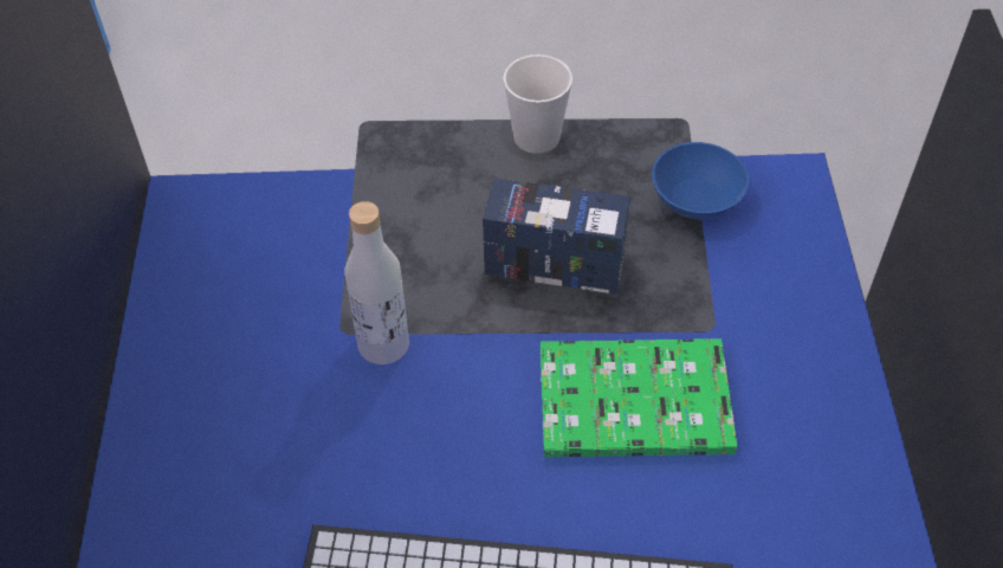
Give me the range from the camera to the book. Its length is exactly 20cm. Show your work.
Actual span = 20.0 cm (your figure)
Edge pixels: (542, 399), (729, 396)
Span in pixels = sqrt((729 - 542)^2 + (399 - 396)^2) = 187 px
Focal length ≈ 1230 px
Depth = focal length * actual span / span in pixels = 1230 * 20.0 / 187 = 131.6 cm
